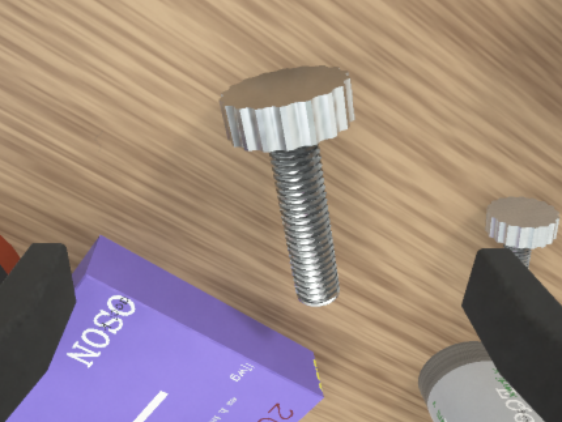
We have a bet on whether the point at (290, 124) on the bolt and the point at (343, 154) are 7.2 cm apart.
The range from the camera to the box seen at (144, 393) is 23.9 cm.
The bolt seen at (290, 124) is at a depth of 16.9 cm.
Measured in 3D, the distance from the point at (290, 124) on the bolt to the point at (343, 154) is 6.4 cm.
